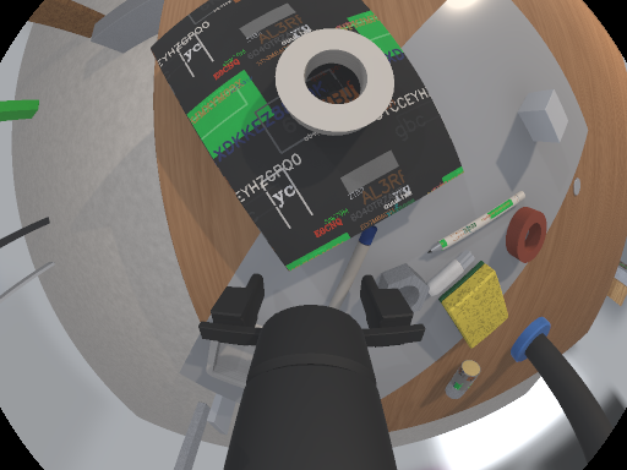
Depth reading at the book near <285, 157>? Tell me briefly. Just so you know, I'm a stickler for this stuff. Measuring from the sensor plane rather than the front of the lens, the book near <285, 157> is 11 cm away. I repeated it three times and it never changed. That's given as 11 cm.
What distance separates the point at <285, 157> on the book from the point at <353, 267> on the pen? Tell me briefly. It comes to 8.4 cm.
